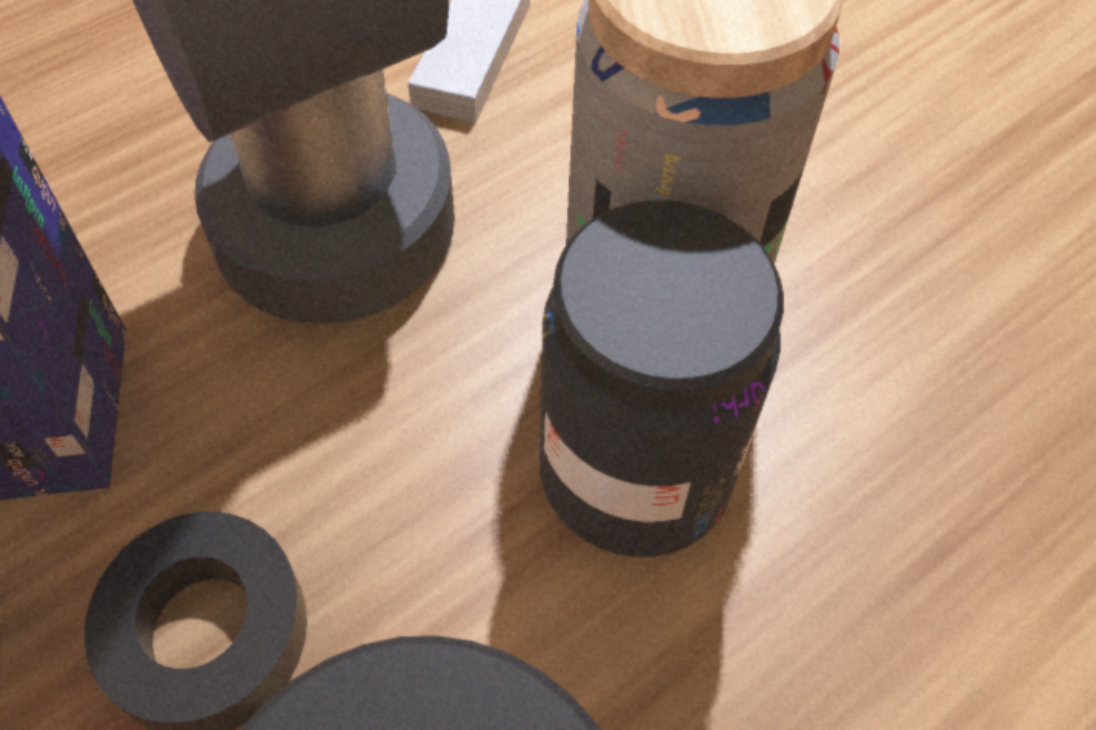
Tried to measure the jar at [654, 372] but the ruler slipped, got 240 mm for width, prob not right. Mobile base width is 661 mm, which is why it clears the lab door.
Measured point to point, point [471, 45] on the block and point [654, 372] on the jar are 236 mm apart.
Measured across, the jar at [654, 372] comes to 58 mm.
